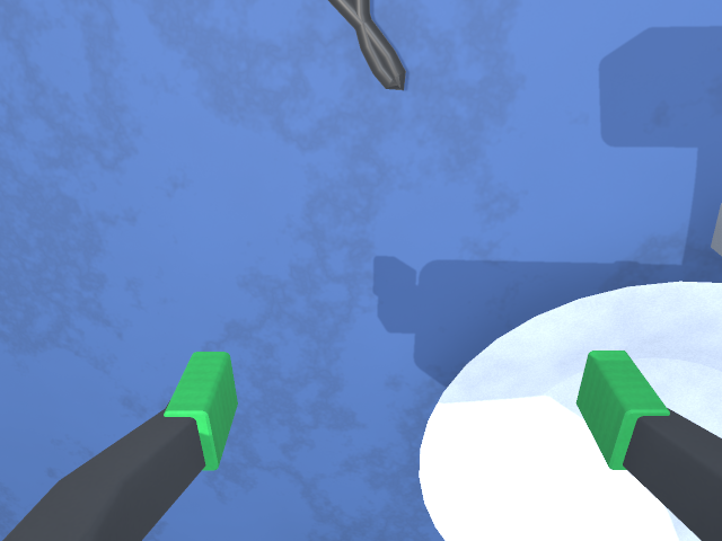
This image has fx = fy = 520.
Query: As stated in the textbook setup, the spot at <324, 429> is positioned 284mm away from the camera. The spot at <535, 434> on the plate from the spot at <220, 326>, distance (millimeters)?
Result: 168mm
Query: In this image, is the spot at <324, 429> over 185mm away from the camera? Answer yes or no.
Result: Yes
